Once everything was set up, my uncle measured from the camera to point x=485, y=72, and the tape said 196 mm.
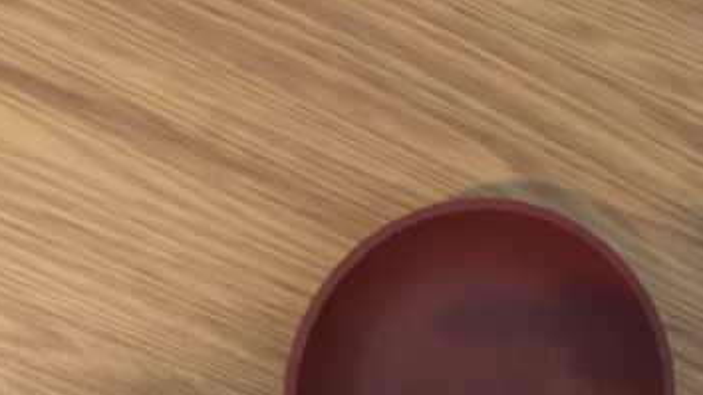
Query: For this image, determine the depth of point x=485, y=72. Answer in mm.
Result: 196 mm
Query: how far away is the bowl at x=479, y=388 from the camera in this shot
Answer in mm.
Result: 187 mm
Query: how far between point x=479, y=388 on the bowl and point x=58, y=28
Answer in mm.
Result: 159 mm
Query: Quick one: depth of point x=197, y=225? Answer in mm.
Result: 185 mm
